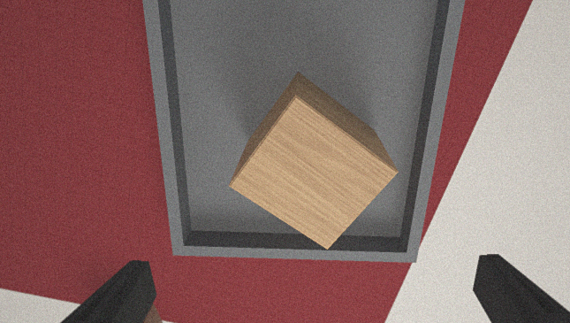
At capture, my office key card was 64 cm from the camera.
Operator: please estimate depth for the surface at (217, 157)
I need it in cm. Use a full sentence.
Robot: The distance between the lens and the surface at (217, 157) is 22.7 cm.
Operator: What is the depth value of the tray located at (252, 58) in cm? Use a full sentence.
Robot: The distance between the lens and the tray located at (252, 58) is 20.6 cm.
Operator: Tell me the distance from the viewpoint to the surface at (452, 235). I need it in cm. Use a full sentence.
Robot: The distance from the camera to the surface at (452, 235) is 24.2 cm.
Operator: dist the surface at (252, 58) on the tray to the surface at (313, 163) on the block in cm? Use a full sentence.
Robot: Measured in 3D, the distance from the surface at (252, 58) on the tray to the surface at (313, 163) on the block is 7.8 cm.
